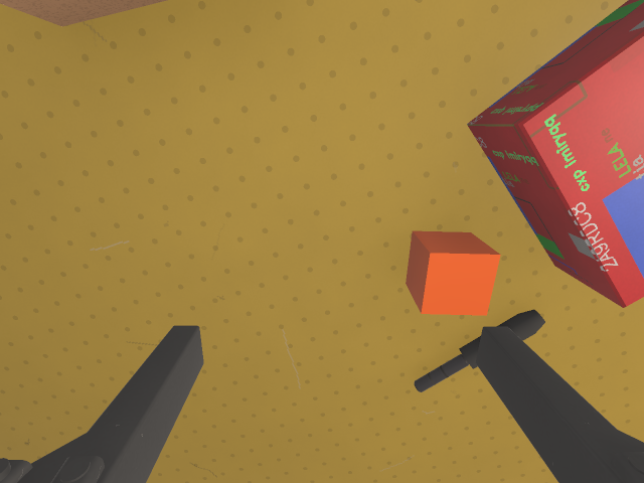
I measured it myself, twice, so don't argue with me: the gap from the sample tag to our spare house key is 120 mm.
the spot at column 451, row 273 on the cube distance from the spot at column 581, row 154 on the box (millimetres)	55
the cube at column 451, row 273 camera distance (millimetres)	126
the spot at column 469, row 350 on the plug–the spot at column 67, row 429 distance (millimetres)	232
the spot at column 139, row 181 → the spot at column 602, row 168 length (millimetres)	171
